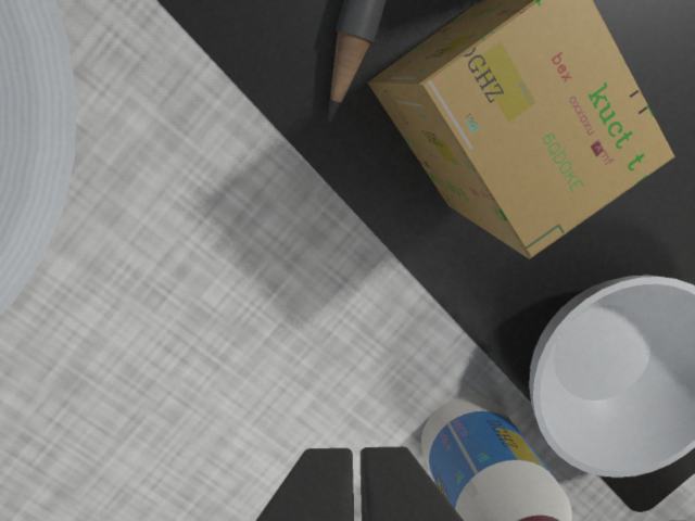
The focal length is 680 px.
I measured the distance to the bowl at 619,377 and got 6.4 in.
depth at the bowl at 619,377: 6.4 in
